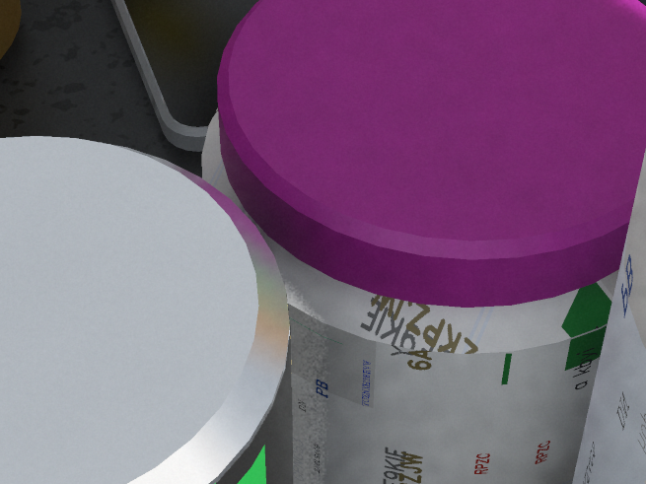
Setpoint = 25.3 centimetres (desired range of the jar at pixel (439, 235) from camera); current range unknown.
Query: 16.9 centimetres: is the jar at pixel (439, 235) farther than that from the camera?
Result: Yes
